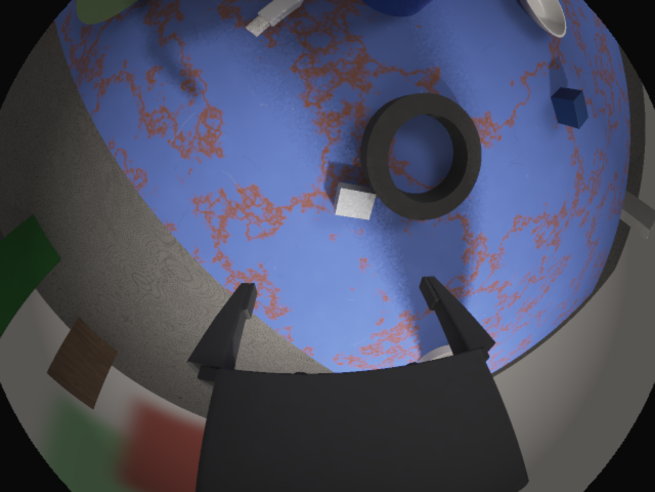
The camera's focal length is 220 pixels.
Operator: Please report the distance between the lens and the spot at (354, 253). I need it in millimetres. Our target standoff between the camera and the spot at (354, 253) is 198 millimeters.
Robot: Depth: 230 millimeters.
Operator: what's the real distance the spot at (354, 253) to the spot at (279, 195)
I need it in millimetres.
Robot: ~97 millimeters
